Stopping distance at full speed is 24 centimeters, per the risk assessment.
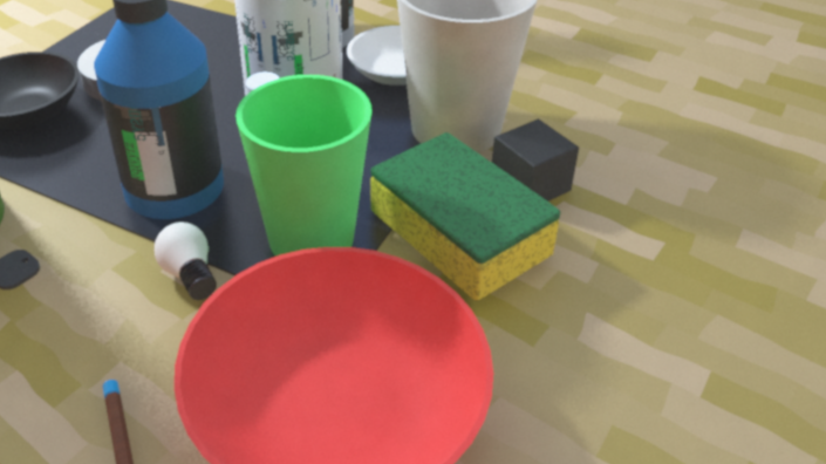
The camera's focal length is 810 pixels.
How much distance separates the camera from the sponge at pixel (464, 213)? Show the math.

Actual size ≈ 6.9 cm
Endpoints: (424, 254), (499, 169)
Size in the image = sqrt((499 - 424)^2 + (254 - 169)^2) = 113 px
Distance from the camera = focal length * actual size / size in the image = 810 * 6.9 / 113 = 49.5 cm
